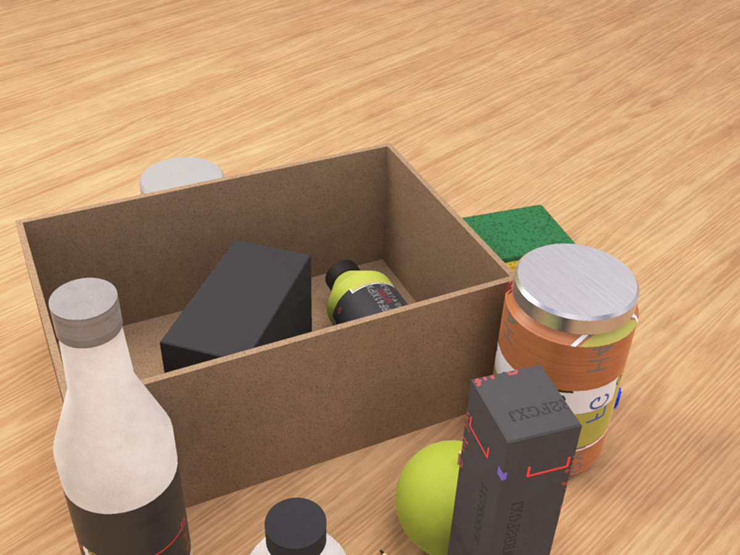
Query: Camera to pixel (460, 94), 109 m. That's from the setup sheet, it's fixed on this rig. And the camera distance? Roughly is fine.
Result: 109 m can't be right. It looks like about 109 cm.
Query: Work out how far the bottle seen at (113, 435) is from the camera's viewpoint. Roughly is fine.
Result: Depth: 43 cm.
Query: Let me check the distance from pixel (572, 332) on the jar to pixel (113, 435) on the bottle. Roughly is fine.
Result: About 27 cm.
